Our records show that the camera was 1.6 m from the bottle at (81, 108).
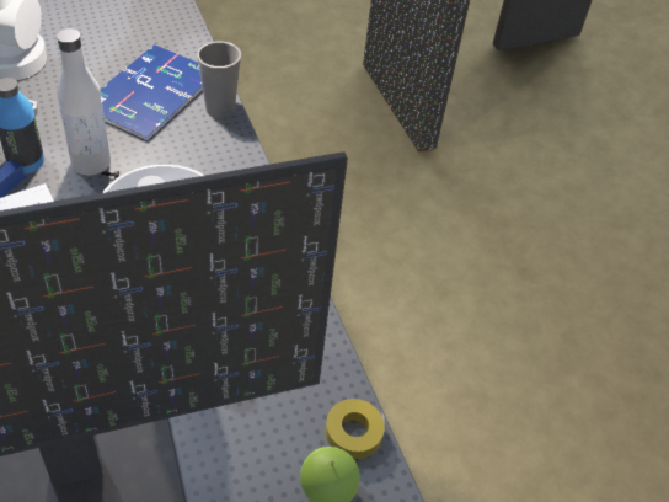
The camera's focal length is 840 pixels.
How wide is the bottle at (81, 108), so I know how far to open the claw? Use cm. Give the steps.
Depth ≈ 160.0 cm (as stated)
Opposite edges: (59, 106), (100, 97)
Size in the image = √((100 − 59)² + (106 − 97)²) = 42 px
True size = depth × size in the image ÷ focal length = 160.0 × 42 ÷ 840 = 8.0 cm
